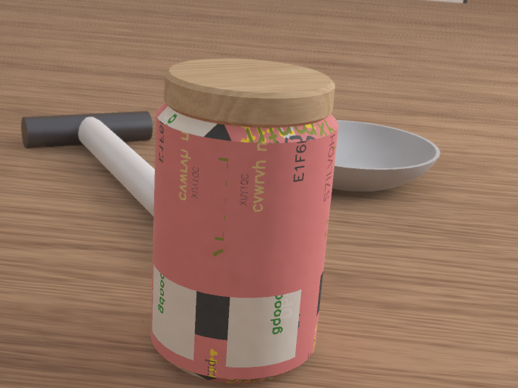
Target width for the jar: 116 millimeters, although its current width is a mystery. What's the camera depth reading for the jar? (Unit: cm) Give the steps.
Physical span: about 8.0 cm
Edge pixels: (153, 218), (328, 223)
Span in pixels = sqrt((328 - 153)^2 + (223 - 218)^2) = 175 px
Focal length: about 830 px
Depth = focal length * physical span / span in pixels = 830 * 8.0 / 175 = 37.9 cm
